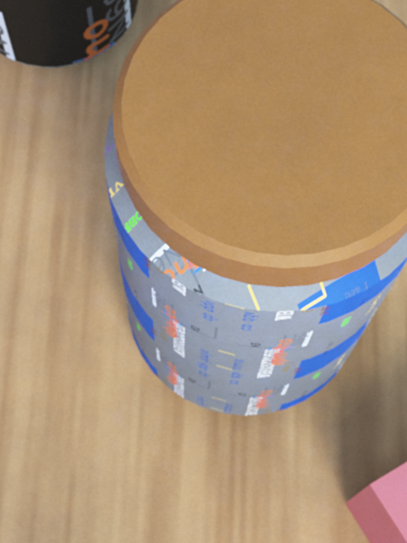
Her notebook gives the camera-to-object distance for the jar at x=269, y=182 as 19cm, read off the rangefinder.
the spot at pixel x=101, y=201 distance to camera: 32.9cm
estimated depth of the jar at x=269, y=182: 19cm
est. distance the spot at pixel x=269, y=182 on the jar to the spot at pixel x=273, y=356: 5.9cm
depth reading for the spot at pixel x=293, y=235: 18.6cm
